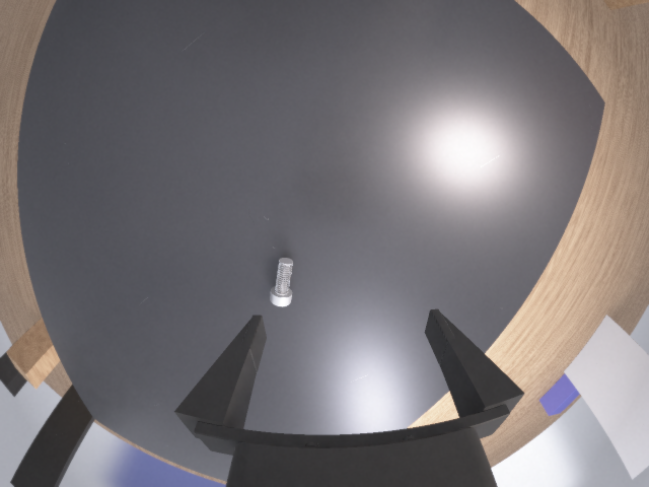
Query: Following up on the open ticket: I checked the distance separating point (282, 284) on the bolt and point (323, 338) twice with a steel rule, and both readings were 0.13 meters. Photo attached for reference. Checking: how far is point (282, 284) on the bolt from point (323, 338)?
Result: 0.13 meters
